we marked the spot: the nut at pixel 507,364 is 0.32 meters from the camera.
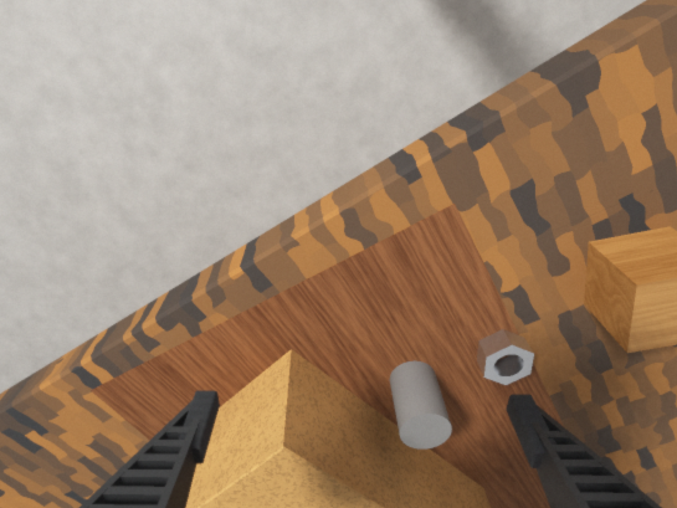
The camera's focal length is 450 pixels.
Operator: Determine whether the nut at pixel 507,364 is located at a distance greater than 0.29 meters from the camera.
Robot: yes
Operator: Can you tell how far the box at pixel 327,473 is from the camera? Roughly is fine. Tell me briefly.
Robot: It's 0.26 meters away.
